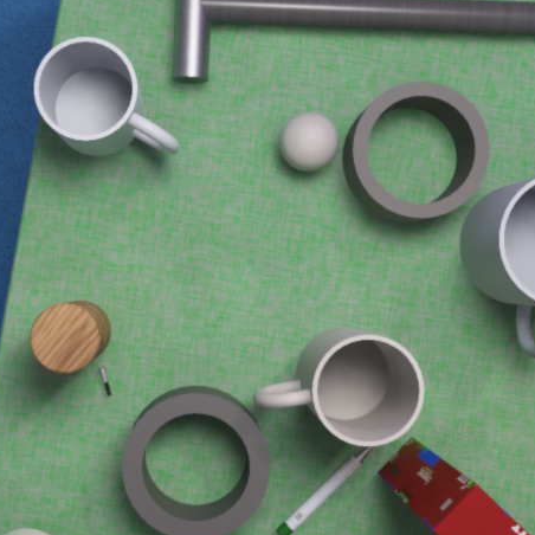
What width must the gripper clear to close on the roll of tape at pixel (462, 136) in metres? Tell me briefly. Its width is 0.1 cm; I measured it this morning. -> That 0.1 cm doesn't fit this picture. I'd estimate 0.102 meters.
